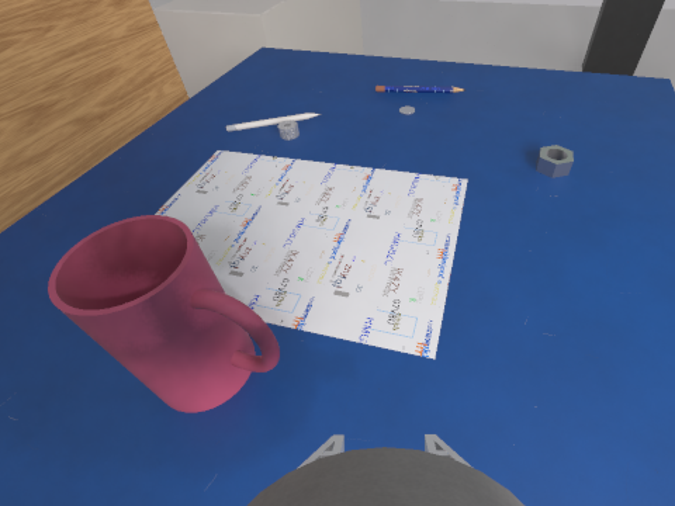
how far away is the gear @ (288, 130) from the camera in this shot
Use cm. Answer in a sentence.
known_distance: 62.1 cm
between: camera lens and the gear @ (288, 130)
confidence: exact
Along the camera's viewing axis, the gear @ (288, 130) is 62.1 cm out.
